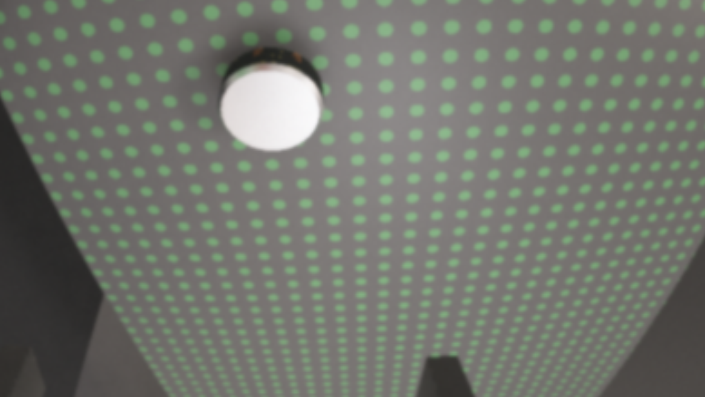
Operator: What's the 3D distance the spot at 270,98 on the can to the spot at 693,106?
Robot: 41.1cm
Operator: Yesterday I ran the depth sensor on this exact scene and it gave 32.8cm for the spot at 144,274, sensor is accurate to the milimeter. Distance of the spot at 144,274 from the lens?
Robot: 32.8cm
